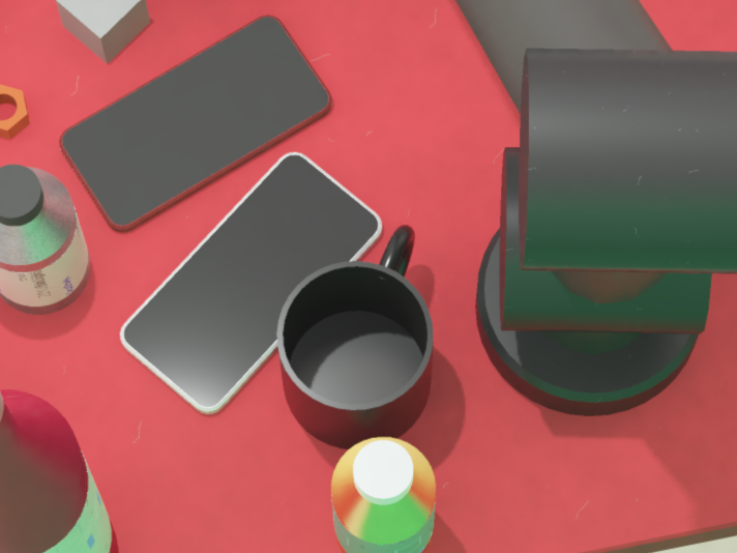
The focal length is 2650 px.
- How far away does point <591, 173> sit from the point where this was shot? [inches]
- 43 in
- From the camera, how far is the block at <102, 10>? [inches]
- 59 in
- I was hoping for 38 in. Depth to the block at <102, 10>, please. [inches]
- 59 in
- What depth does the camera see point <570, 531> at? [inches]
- 57 in
